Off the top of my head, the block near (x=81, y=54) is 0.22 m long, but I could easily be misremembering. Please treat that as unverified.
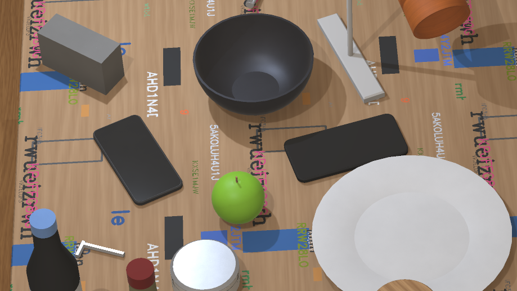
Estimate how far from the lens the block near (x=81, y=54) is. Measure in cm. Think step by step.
Real span ≈ 12.7 cm
Opposite edges: (37, 32), (124, 75)
Span in the image = √((124 - 37)² + (75 - 32)²) = 97 px
Focal length ≈ 2220 px
Depth = focal length × real span / span in the image = 2220 × 12.7 / 97 = 290.7 cm
